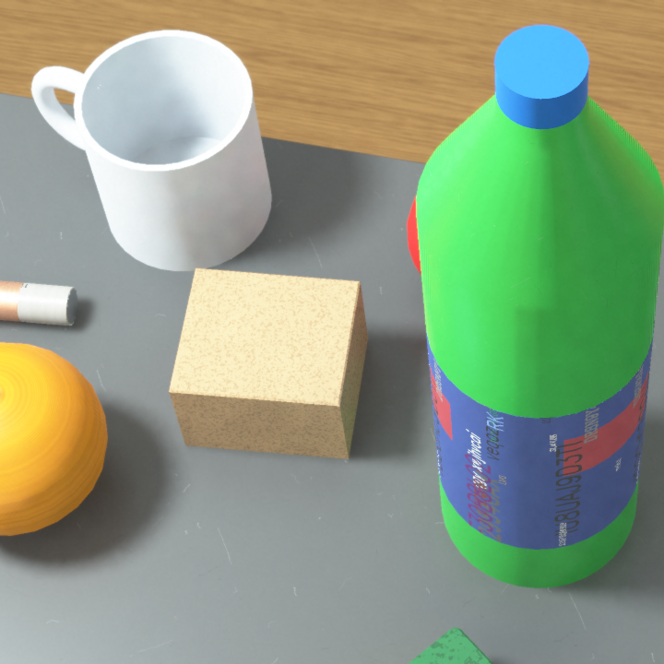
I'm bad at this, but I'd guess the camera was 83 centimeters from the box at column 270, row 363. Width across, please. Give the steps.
Depth ≈ 90.2 cm
Endpoints: (177, 355), (361, 370)
Apparent size = √((361 - 177)² + (370 - 355)²) = 185 px
Focal length ≈ 2020 px
Physical size = depth × apparent size / focal length = 90.2 × 185 / 2020 = 8.3 cm
